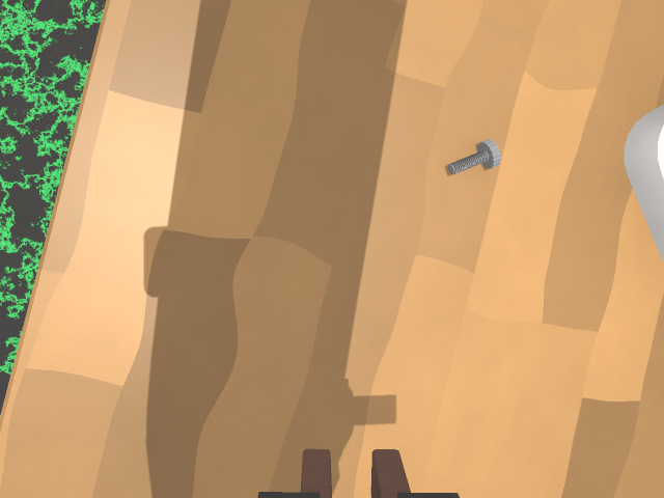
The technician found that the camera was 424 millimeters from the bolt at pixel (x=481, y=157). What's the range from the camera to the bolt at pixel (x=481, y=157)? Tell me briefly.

The bolt at pixel (x=481, y=157) has a depth from the camera of 424 millimeters.

